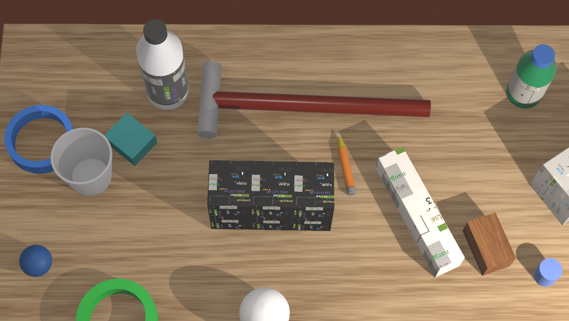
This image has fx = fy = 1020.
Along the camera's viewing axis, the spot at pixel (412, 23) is 2.23 m out.
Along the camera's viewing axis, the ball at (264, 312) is 1.29 m out.
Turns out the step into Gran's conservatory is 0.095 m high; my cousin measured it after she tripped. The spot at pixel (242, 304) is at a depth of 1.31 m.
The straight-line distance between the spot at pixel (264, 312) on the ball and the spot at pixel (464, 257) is 0.28 m.
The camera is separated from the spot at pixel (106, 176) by 1.37 m.
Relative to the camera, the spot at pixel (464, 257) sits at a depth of 1.34 m.
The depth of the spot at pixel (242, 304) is 1.31 m.
